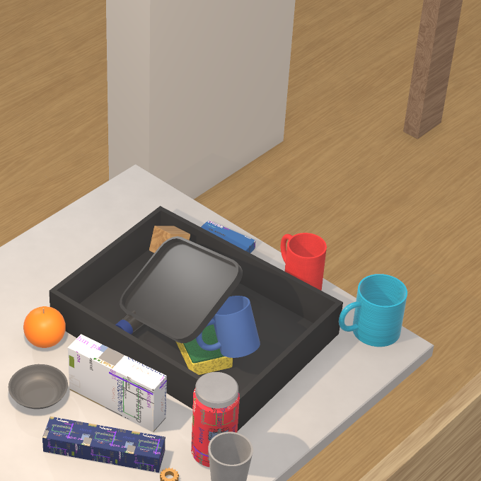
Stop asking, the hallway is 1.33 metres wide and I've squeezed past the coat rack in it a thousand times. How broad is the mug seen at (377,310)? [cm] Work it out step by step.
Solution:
Depth ≈ 230.5 cm
Opposite edges: (357, 296), (402, 324)
Span in pixels = √((402 − 357)² + (324 − 296)²) = 53 px
Focal length ≈ 1370 px
Physical span = depth × span in pixels ÷ focal length = 230.5 × 53 ÷ 1370 = 8.9 cm
